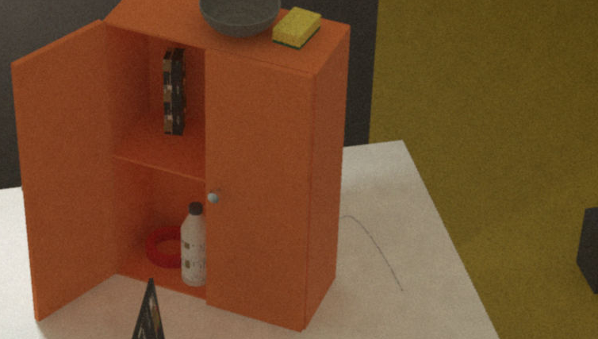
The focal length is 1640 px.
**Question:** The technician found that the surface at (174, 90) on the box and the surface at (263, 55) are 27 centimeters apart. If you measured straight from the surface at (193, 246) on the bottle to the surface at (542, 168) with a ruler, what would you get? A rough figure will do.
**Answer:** approx. 172 centimeters

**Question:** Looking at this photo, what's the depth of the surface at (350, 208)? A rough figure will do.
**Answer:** approx. 312 centimeters

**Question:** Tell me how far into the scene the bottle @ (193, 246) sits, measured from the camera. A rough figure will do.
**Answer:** approx. 287 centimeters

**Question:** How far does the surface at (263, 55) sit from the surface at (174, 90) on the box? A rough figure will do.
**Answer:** 27 centimeters

